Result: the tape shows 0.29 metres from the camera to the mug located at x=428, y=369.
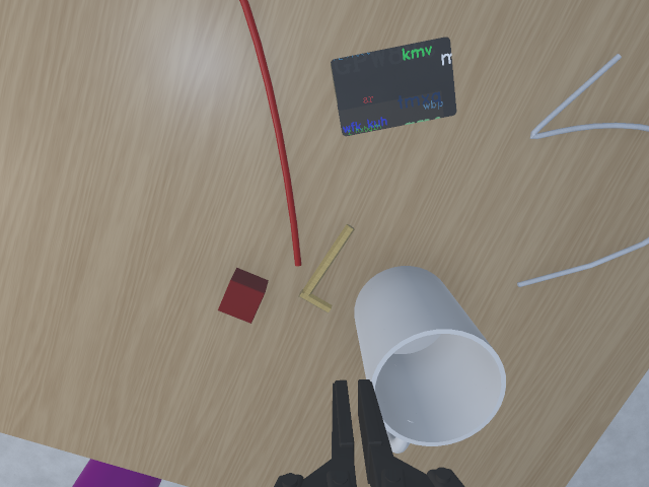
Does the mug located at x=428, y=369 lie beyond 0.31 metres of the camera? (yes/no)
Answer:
no
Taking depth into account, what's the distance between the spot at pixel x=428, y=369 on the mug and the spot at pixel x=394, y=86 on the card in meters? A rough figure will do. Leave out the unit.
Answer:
0.19
